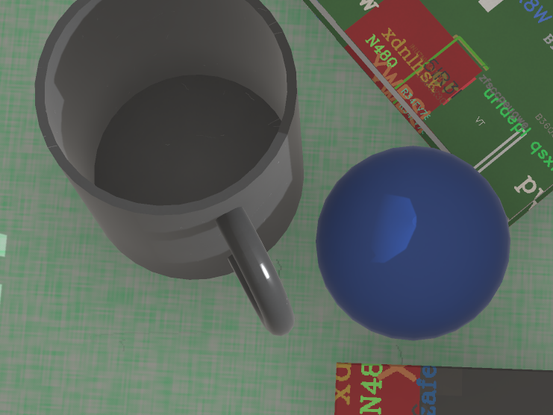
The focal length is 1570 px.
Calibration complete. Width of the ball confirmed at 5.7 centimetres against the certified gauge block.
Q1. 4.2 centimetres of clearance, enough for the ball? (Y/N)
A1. N

